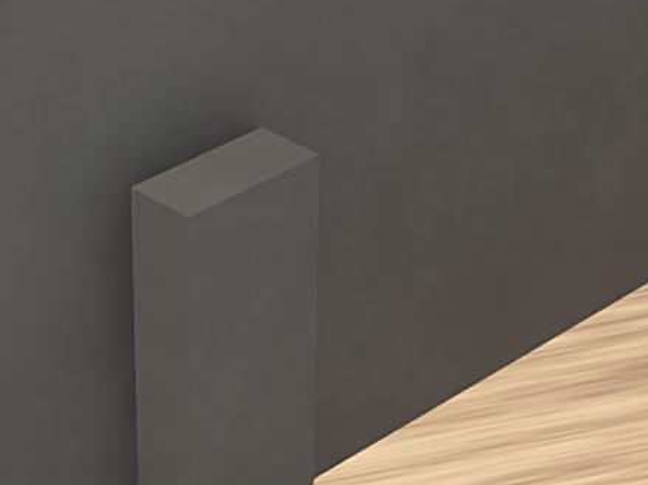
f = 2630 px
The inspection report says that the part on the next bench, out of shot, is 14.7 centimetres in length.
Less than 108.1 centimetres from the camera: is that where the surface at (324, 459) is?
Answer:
yep
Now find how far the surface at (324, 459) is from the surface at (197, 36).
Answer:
That's roughly 19.2 centimetres.
